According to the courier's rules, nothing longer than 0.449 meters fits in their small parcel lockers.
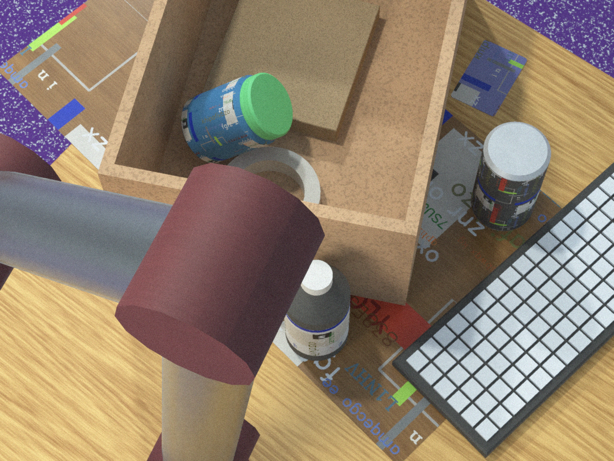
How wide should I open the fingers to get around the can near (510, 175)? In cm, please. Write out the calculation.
Distance ≈ 124.0 cm
Edge pixels: (478, 168), (541, 184)
Apparent size = √((541 - 478)² + (184 - 168)²) = 65 px
Focal length ≈ 1260 px
Actual size = distance · apparent size / focal length = 124.0 · 65 / 1260 = 6.4 cm
